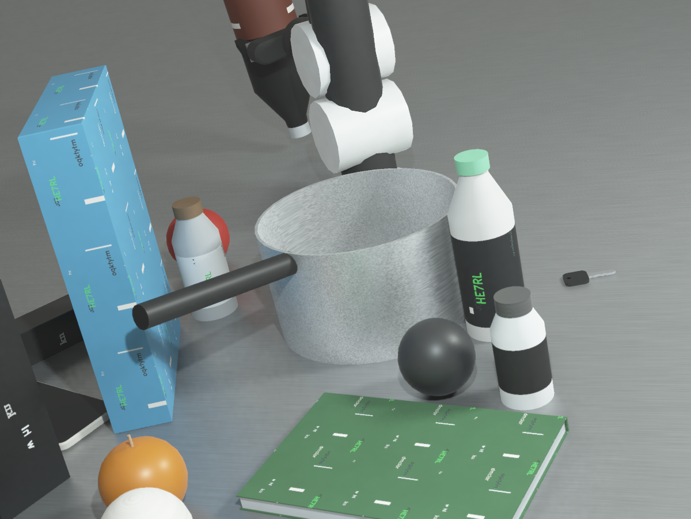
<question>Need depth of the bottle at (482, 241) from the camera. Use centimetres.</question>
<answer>103 cm</answer>
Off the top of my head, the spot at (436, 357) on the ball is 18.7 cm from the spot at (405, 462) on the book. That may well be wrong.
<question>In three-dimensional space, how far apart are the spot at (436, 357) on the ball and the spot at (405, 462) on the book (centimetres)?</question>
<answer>10.3 cm</answer>
